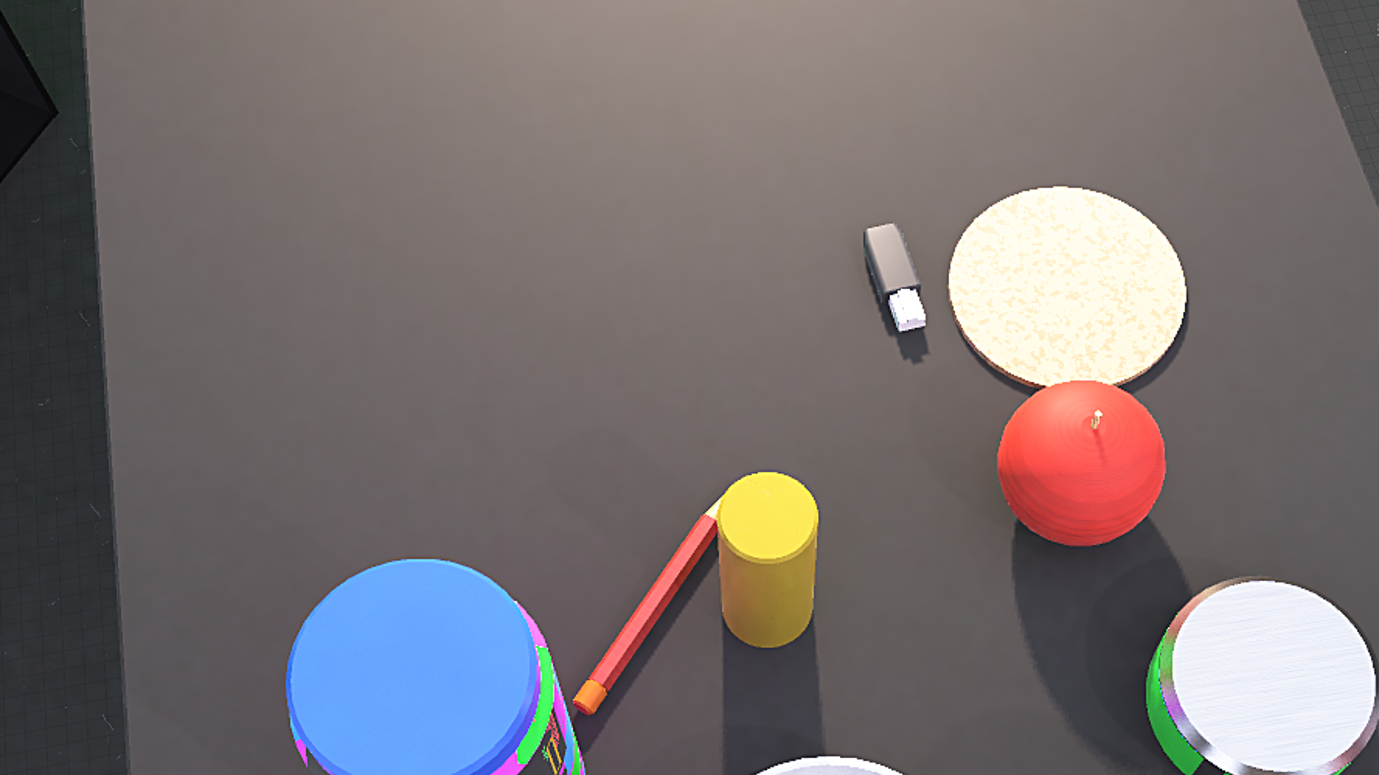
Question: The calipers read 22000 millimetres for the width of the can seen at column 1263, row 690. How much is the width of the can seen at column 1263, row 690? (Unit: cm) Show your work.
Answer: 22000 millimetres can't be right, so I'll go by the picture.
Distance from the camera ≈ 68.2 cm
Endpoints: (1181, 771), (1342, 609)
Span in the image = √((1342 - 1181)² + (771 - 609)²) = 228 px
Focal length ≈ 1780 px
True span = distance from the camera × span in the image / focal length = 68.2 × 228 / 1780 = 8.7 cm
